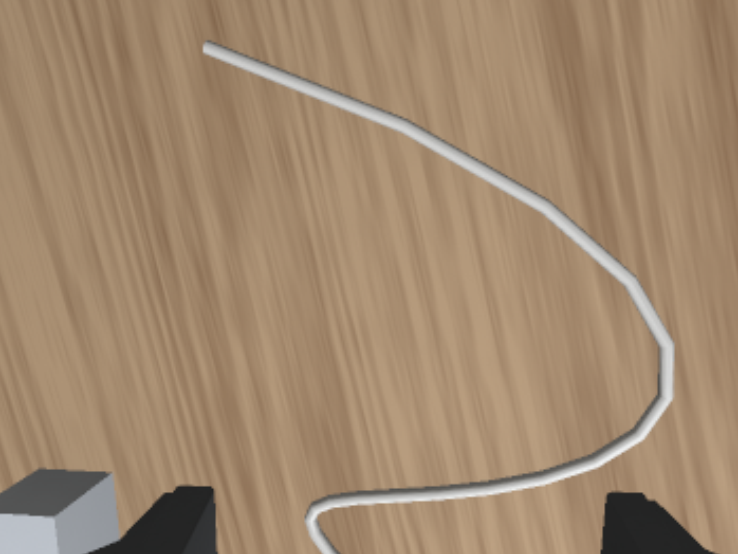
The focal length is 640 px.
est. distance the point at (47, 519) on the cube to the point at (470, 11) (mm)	189
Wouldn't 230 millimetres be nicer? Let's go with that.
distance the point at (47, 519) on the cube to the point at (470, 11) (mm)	189
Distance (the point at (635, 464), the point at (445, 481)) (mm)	55
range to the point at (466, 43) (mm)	171
